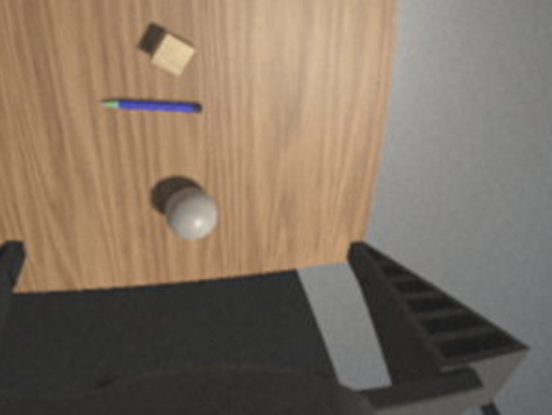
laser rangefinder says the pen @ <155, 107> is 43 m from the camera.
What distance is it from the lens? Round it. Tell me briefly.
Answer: About 43 centimeters, going by the photo. Is 43 m a typo?
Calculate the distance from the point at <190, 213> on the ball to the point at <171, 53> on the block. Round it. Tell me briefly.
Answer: My estimate is 16 centimeters.
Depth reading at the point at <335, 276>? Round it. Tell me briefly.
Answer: 182 centimeters.
